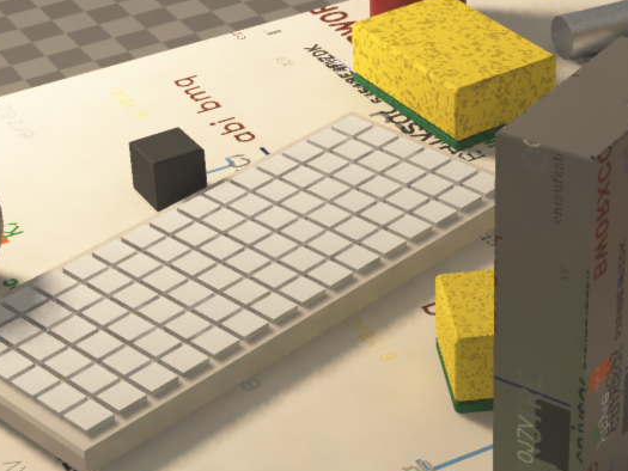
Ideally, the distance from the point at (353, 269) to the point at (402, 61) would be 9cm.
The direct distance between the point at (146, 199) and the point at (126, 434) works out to 22cm.
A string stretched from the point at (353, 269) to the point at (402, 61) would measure 19cm.
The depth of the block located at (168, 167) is 102cm.
